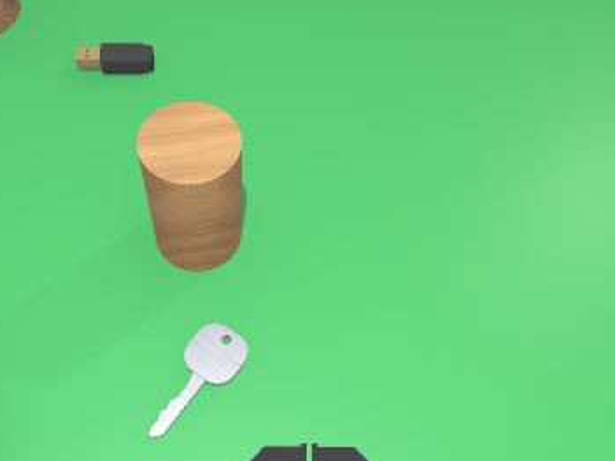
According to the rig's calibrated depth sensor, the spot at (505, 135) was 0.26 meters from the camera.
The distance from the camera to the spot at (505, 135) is 0.26 meters.
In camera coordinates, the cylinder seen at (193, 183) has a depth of 0.18 meters.
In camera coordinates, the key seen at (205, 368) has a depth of 0.2 meters.
